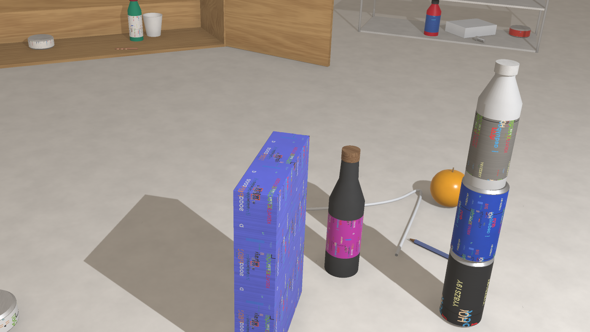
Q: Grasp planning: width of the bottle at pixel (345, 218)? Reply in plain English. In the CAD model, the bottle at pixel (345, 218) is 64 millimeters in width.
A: 64 millimeters
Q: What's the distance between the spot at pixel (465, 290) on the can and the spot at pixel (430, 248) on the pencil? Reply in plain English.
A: I get 243 millimeters.
